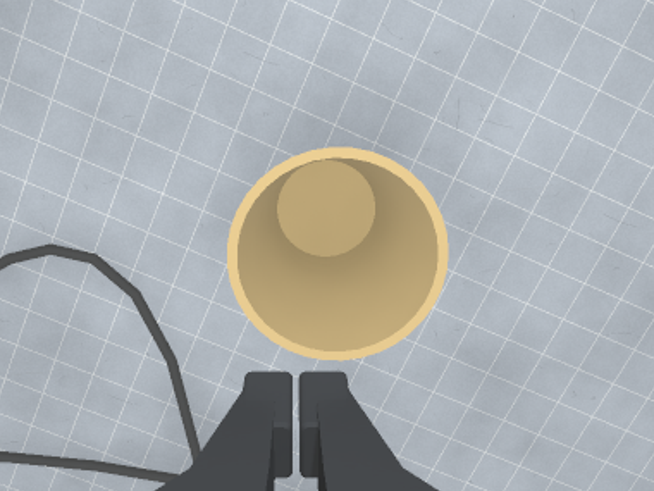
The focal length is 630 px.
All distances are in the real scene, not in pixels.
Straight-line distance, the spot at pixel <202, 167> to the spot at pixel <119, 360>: 9.4cm.
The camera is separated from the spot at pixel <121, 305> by 26.7cm.
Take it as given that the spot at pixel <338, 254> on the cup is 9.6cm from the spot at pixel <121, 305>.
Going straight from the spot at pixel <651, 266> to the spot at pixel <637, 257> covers 0.7cm.
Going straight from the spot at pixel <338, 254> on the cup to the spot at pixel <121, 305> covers 9.6cm.
